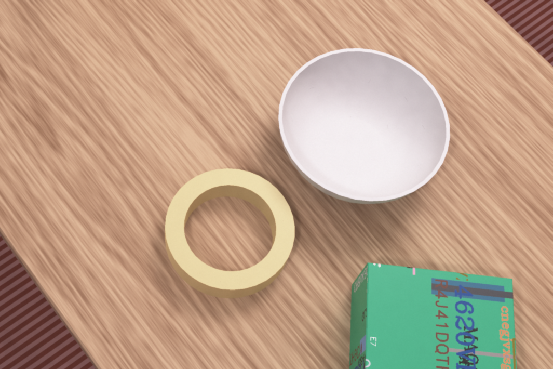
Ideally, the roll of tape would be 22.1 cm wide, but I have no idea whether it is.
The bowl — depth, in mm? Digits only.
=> 732
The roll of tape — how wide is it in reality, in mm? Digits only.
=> 106
